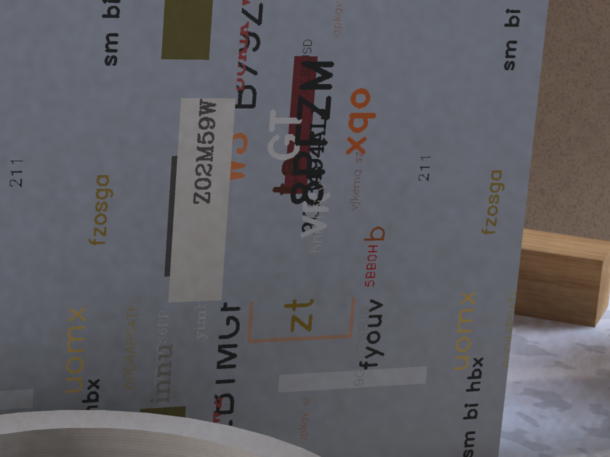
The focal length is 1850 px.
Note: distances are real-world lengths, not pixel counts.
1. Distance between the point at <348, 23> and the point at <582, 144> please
approx. 24.2 cm
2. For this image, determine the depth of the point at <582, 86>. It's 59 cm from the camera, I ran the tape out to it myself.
59 cm
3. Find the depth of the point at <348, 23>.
approx. 36.9 cm
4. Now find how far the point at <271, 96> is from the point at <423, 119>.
approx. 3.4 cm
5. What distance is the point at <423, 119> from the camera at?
approx. 38.1 cm
